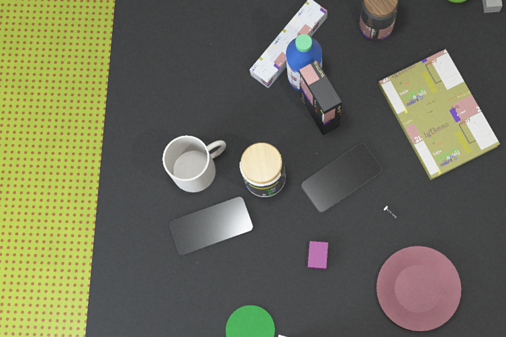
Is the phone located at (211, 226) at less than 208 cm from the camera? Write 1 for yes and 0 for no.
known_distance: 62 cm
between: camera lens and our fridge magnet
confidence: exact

1

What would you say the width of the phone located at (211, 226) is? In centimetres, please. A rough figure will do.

7 cm

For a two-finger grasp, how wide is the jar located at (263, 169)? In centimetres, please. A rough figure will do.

8 cm

